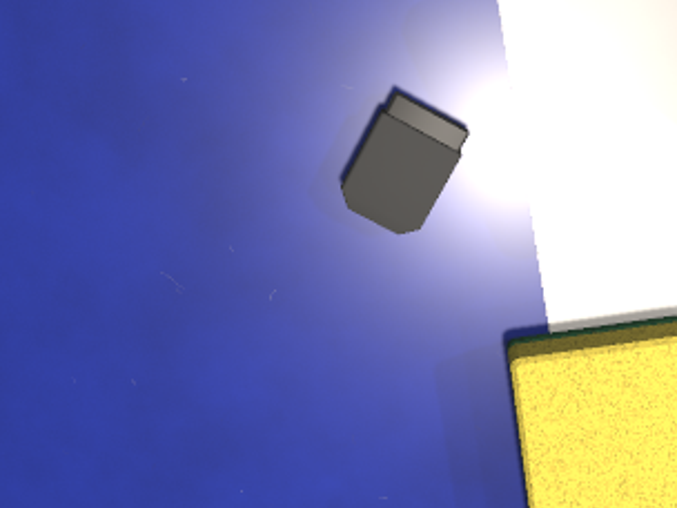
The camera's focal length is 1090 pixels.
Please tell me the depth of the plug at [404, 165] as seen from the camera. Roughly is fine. The plug at [404, 165] sits about 0.4 m away.
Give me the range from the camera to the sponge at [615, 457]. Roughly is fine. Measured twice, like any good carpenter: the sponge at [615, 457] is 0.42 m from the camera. 0.42 m from the camera.
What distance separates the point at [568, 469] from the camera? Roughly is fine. 0.42 m.
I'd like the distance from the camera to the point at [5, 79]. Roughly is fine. Depth: 0.42 m.
